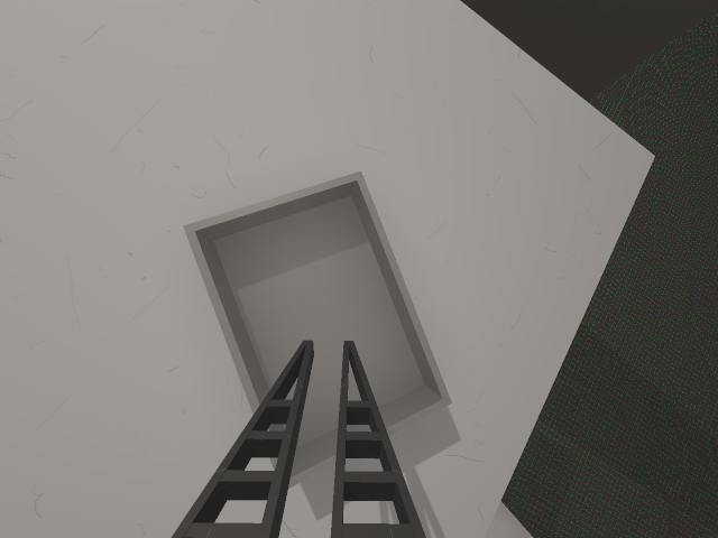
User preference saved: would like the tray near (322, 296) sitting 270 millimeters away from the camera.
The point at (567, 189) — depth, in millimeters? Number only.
217

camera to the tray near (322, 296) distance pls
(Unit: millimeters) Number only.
173

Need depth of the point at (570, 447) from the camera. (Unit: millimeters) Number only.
935

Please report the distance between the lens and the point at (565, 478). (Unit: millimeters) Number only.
922

